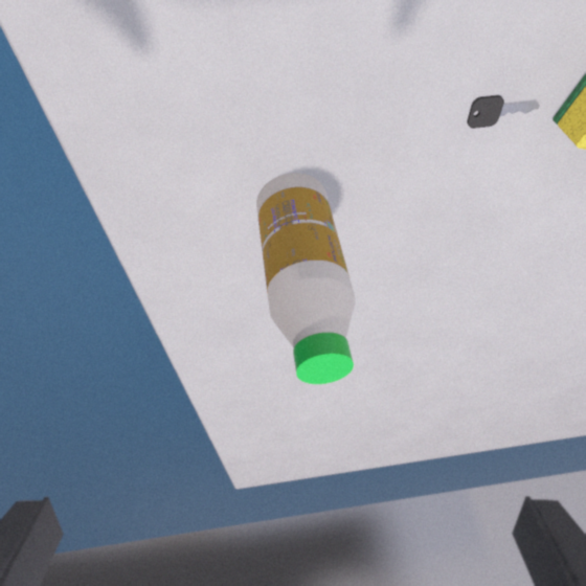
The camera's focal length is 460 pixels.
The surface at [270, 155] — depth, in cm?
29.1
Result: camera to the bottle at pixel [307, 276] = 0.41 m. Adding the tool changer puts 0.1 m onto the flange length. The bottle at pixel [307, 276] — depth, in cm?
41
